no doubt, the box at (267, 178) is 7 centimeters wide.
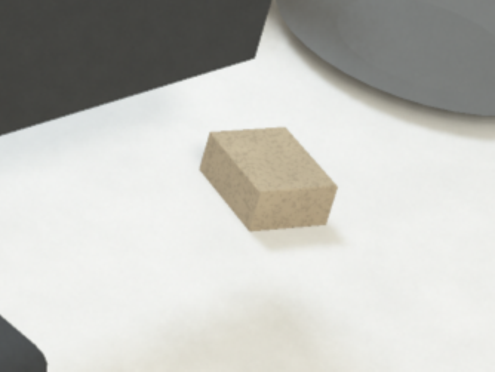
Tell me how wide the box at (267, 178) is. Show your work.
True size ≈ 7.0 cm, as given
There's nothing to calculate: the width is 7.0 cm.
